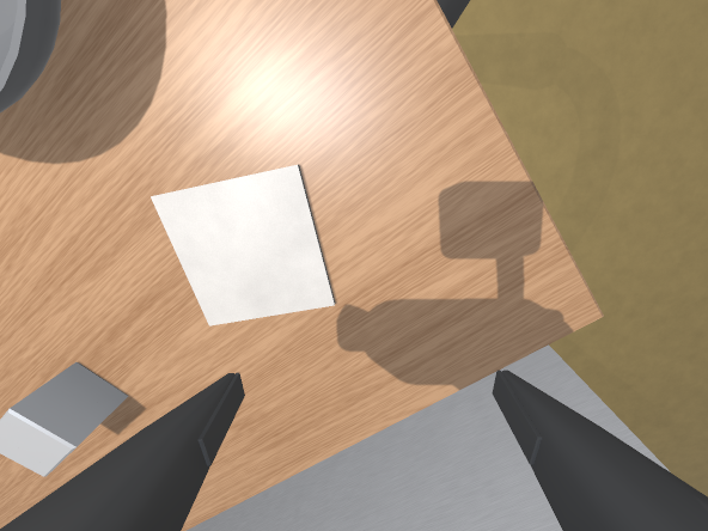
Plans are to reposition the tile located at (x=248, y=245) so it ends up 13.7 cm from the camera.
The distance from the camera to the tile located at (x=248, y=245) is 17.9 cm.
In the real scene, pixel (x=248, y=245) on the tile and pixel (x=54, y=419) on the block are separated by 18 cm, point to point.
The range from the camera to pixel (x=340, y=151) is 16 cm.
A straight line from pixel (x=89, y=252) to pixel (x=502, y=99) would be 102.6 cm long.
